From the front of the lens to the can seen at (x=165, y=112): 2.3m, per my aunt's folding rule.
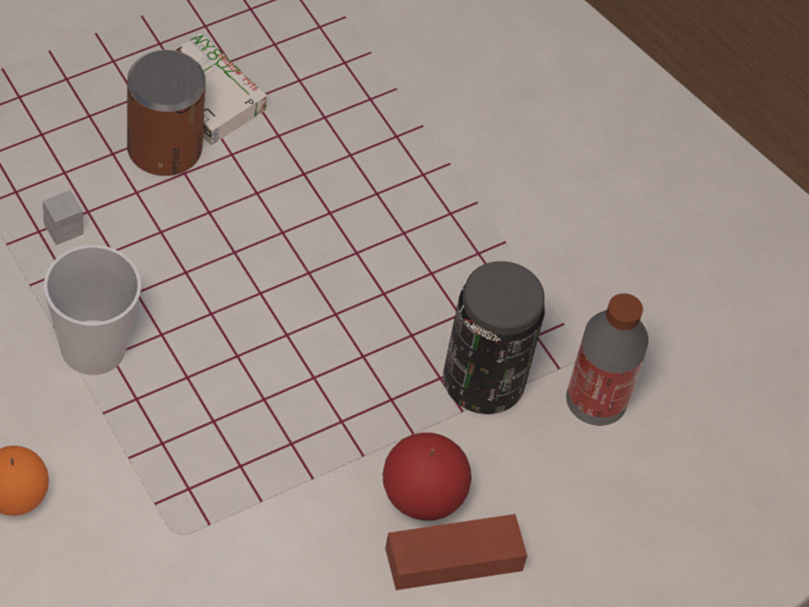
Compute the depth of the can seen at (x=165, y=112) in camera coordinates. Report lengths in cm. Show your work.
Distance ≈ 230.0 cm, as given
So the depth is 230.0 cm.
